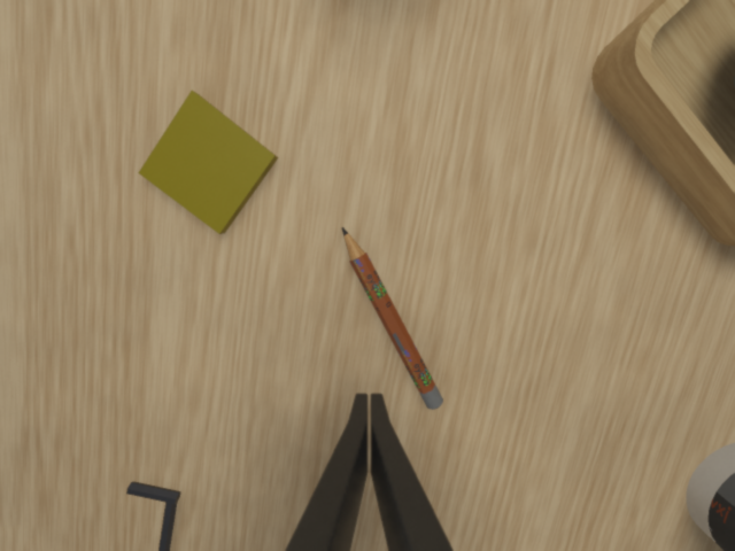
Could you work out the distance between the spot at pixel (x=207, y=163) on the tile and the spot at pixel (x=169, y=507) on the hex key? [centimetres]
20.6
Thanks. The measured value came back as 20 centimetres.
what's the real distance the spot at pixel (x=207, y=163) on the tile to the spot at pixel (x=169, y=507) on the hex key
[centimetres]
20
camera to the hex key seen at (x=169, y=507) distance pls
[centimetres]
21.6
